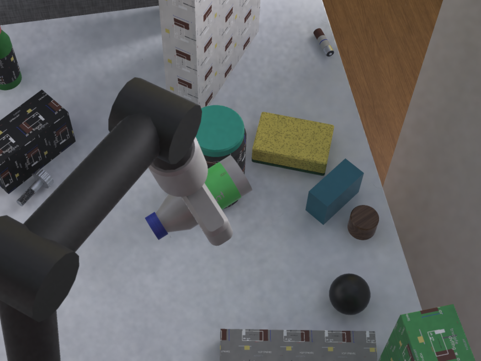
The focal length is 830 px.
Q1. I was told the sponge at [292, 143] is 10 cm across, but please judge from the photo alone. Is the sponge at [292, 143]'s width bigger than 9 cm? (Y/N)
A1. N

